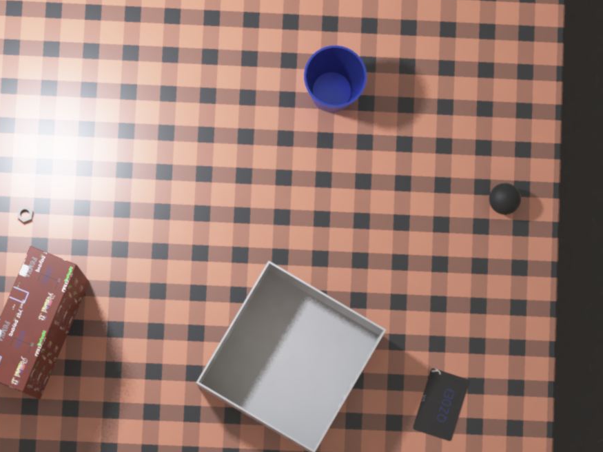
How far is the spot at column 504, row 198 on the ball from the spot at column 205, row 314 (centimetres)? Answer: 43
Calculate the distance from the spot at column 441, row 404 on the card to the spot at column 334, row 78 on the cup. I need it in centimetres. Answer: 46
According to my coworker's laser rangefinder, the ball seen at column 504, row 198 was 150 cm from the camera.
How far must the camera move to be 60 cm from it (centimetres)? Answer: 90
